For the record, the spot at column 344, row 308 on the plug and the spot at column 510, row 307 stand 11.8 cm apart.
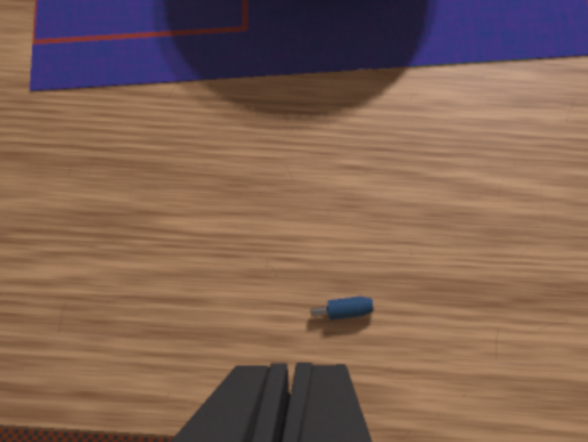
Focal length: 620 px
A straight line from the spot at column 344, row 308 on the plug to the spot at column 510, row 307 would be 11.8 cm long.
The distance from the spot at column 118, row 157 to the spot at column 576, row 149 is 34.5 cm.
